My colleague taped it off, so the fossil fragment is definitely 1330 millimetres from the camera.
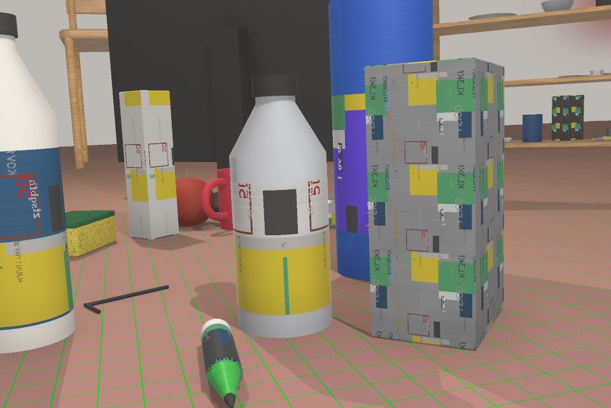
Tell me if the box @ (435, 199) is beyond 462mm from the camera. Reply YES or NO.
NO.
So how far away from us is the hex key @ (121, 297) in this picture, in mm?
~499mm.
